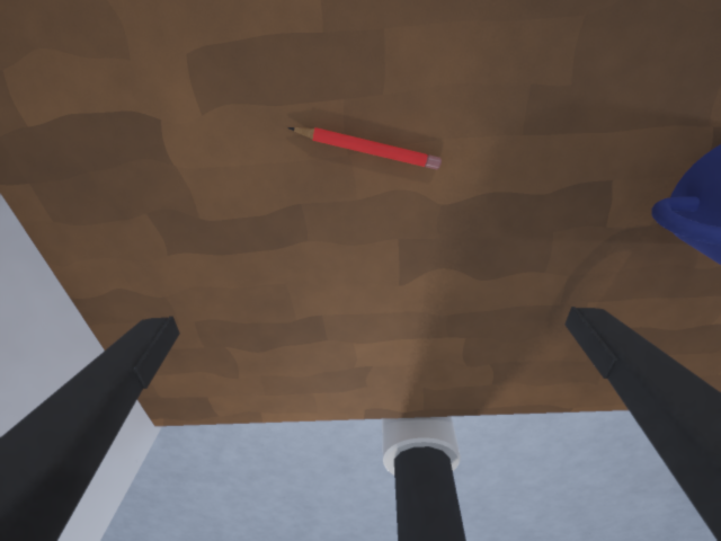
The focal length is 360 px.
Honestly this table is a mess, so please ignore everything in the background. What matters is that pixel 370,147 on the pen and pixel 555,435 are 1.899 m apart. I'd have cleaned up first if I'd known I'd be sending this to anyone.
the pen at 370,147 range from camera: 0.266 m.
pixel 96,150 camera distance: 0.281 m.
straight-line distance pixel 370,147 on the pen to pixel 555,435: 1.899 m.
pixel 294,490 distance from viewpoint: 2.023 m.
